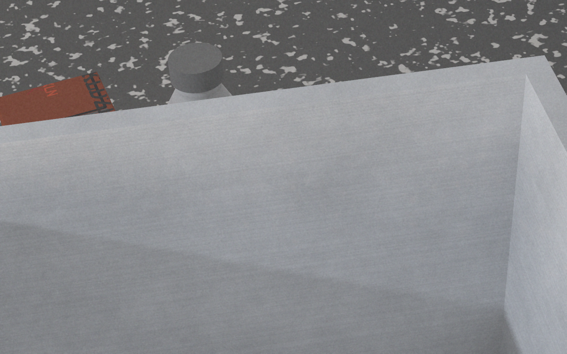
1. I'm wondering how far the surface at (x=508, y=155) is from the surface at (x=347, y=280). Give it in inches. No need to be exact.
They're about 5 inches apart.
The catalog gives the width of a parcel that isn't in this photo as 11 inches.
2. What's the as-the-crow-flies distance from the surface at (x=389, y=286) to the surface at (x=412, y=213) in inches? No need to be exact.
The distance is about 2 inches.
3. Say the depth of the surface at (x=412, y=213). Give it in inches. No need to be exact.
About 25 inches.
